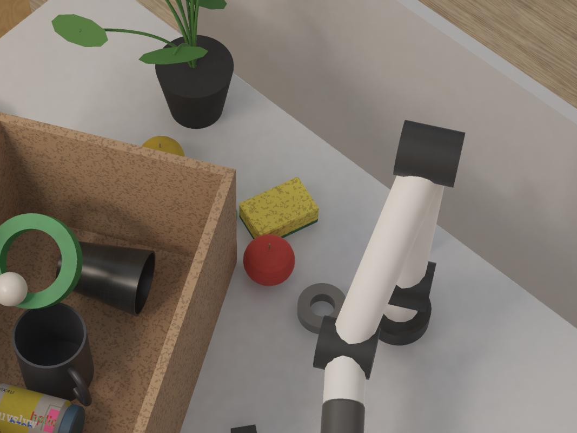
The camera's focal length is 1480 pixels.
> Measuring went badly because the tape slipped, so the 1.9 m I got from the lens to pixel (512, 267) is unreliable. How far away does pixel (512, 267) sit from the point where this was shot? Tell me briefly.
Relative to the camera, pixel (512, 267) sits at a depth of 2.26 m.
